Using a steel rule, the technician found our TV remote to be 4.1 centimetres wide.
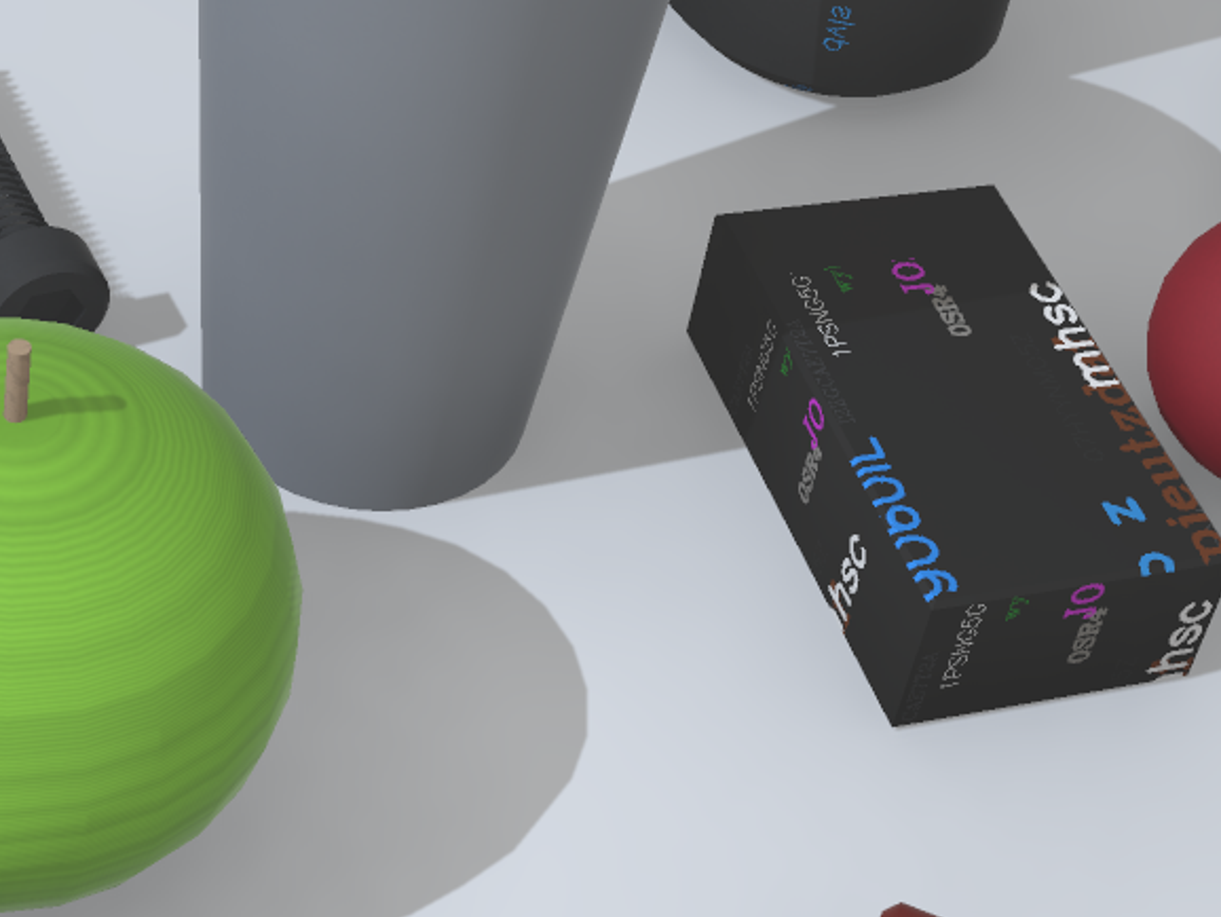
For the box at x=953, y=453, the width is 5 centimetres.
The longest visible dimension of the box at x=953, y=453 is 8 centimetres.
